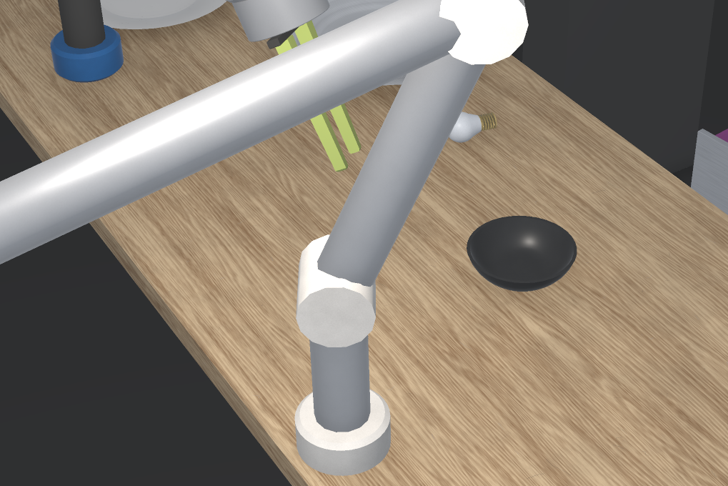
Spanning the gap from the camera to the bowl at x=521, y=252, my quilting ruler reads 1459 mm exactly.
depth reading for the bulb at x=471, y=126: 1603 mm.
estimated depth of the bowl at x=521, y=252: 1459 mm.
